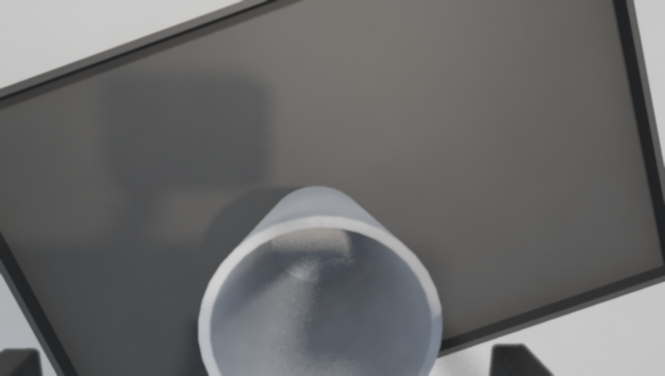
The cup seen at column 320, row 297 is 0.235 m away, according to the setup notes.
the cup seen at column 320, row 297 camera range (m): 0.235
